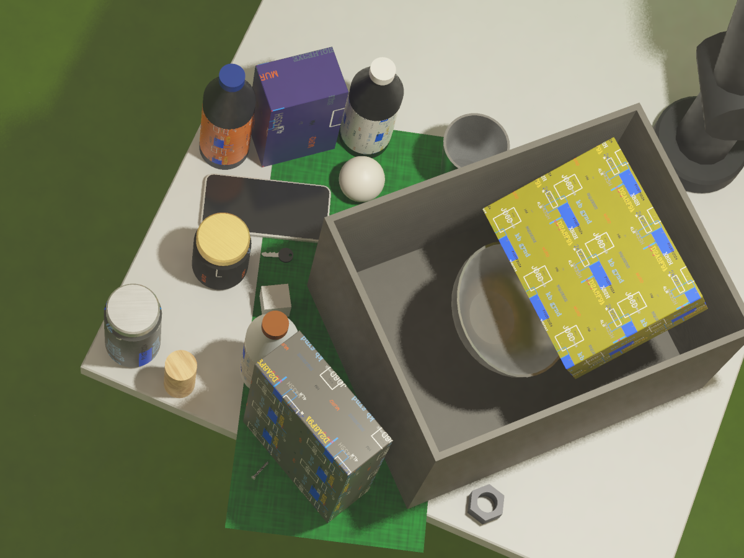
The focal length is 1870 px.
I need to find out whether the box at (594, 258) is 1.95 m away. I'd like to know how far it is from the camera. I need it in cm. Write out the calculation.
Actual span ~ 16.7 cm
Opposite edges: (527, 295), (661, 222)
Span in pixels = sqrt((661 - 527)**2 + (295 - 222)**2) = 153 px
Depth = focal length * actual span / span in pixels = 1870 * 16.7 / 153 = 204.1 cm
